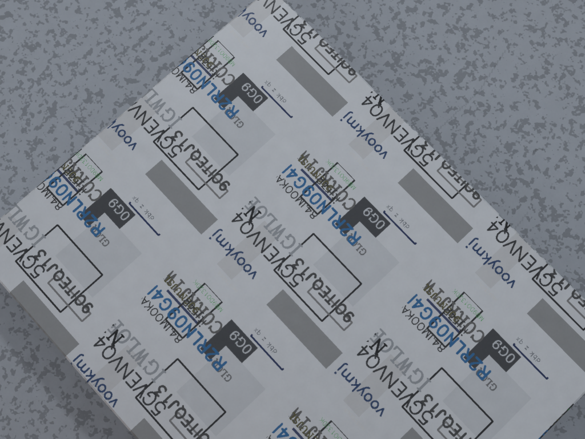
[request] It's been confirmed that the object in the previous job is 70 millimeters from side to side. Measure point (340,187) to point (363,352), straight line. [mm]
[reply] A straight line from point (340,187) to point (363,352) would be 69 millimeters long.
